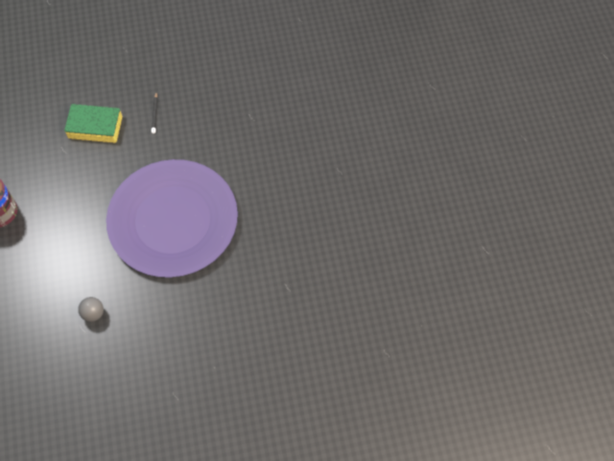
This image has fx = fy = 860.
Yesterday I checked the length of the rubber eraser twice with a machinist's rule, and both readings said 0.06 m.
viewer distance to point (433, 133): 1.66 m.
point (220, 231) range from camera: 1.55 m.
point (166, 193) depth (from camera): 1.59 m.
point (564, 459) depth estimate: 1.39 m.
